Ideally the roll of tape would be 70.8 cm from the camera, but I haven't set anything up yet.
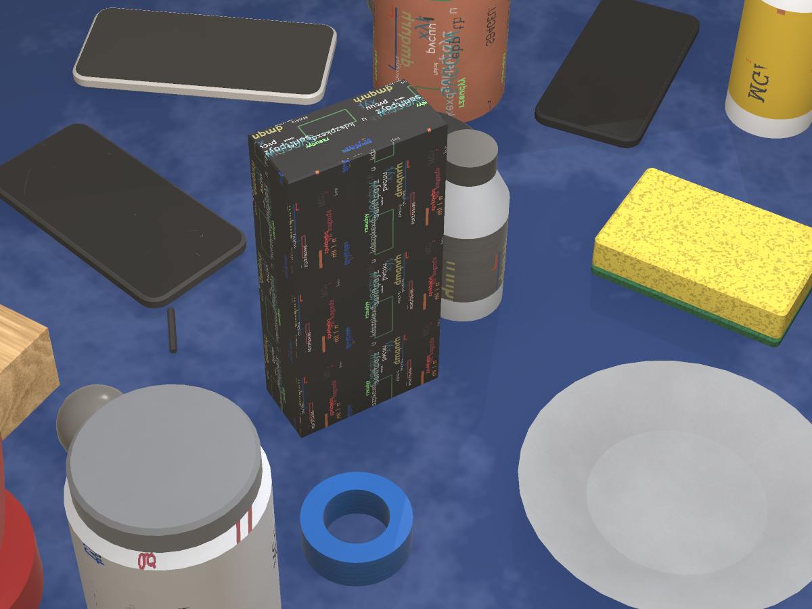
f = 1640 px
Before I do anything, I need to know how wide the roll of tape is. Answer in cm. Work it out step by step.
Depth ≈ 77.3 cm
Opposite edges: (300, 529), (412, 529)
Size in pixels = 412 − 300 = 112 px
Physical size = depth × size in pixels ÷ focal length = 77.3 × 112 ÷ 1640 = 5.3 cm
